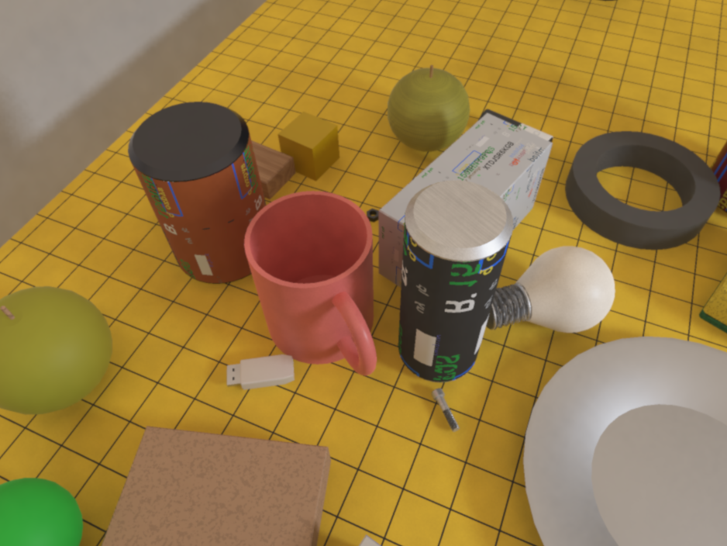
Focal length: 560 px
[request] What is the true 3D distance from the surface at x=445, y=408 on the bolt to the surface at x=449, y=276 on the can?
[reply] It's about 113 mm.
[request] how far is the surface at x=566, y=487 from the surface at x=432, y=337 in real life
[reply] Around 112 mm.
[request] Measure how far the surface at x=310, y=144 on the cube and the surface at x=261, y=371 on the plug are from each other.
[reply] I get 192 mm.
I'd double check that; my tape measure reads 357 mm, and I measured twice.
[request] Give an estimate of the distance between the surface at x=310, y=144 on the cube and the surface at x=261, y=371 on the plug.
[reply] 357 mm, going by the figure you gave.
